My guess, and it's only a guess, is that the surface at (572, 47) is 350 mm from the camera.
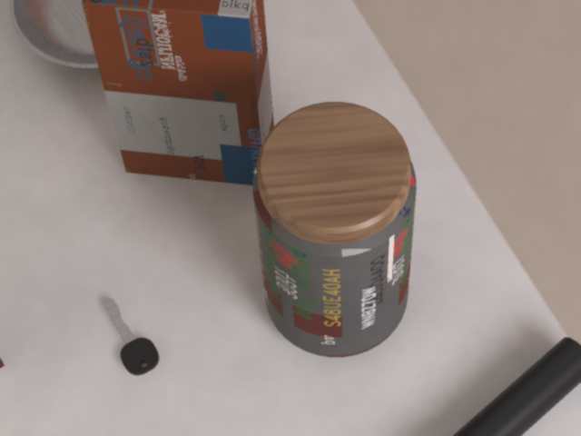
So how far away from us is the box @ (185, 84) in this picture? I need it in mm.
798

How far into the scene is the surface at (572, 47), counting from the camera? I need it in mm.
1923

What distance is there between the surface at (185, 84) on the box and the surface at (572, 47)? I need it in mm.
1214

